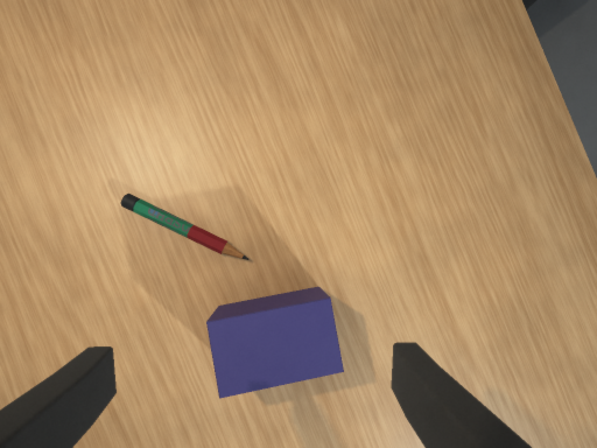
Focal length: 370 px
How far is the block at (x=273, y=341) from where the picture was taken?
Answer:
22.2 cm
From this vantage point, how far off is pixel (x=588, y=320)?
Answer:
29.7 cm
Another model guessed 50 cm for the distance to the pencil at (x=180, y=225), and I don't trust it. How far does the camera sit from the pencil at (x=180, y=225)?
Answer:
26.5 cm
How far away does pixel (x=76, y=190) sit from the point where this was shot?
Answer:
27 cm
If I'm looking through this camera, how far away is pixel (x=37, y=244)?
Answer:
26.7 cm
